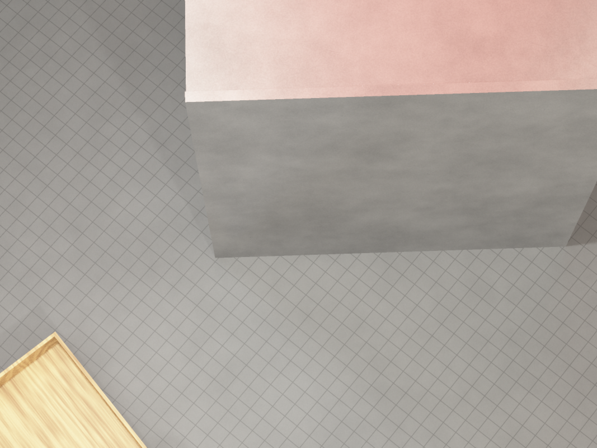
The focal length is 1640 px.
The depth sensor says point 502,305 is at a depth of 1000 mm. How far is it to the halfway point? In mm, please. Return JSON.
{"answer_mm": 500}
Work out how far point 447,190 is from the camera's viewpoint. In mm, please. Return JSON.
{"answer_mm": 906}
